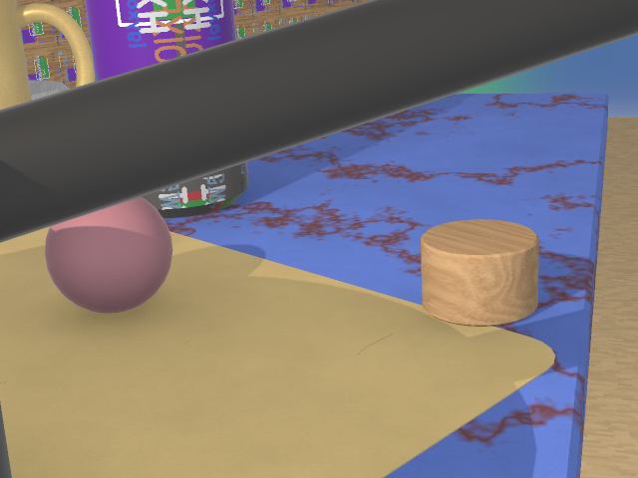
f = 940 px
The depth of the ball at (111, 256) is 0.304 m.
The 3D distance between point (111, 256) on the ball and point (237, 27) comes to 4.112 m.
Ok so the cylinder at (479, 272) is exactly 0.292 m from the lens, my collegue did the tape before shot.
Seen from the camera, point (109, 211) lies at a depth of 0.308 m.
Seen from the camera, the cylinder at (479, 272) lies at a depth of 0.292 m.
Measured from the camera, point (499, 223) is 0.319 m away.
